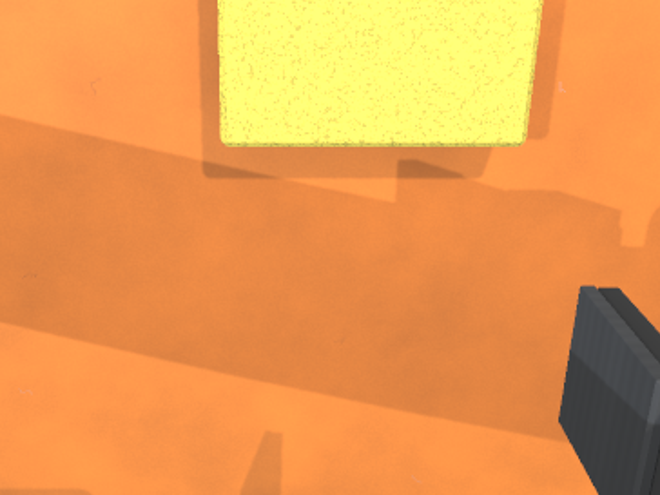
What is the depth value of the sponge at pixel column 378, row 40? 8.3 inches
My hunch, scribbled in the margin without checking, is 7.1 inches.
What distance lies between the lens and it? 8.3 inches
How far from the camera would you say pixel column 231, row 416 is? 11.4 inches
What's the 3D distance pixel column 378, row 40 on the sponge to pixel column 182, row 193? 3.3 inches
